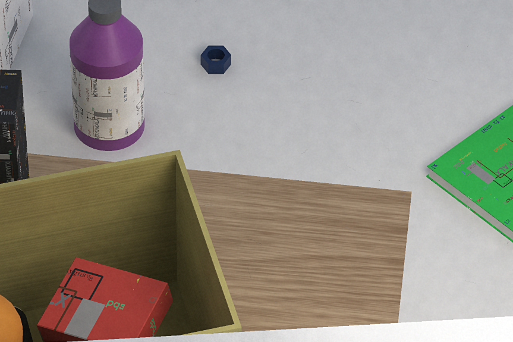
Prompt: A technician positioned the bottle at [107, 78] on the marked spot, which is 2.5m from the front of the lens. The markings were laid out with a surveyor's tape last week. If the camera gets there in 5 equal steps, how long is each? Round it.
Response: 0.5m.

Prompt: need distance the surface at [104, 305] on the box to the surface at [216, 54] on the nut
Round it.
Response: 0.5m.

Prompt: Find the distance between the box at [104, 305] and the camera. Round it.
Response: 2.3m.

